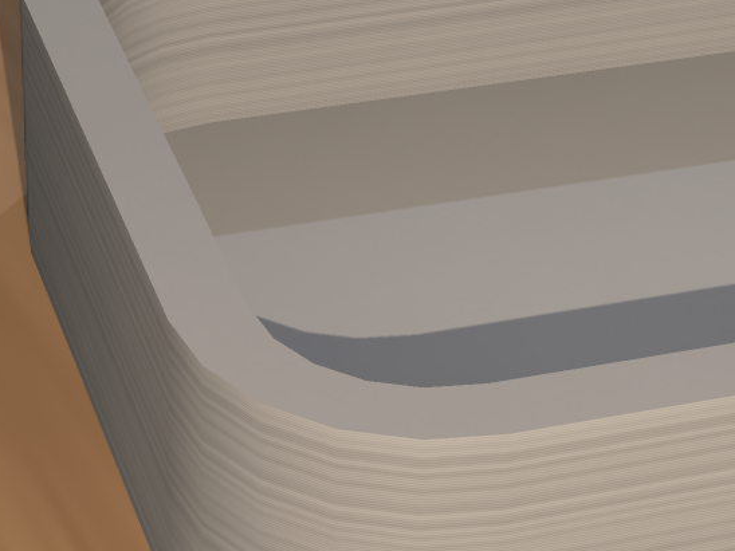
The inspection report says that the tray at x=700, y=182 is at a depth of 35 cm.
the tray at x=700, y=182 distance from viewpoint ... 35 cm
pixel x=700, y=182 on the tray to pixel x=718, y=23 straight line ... 2.8 cm
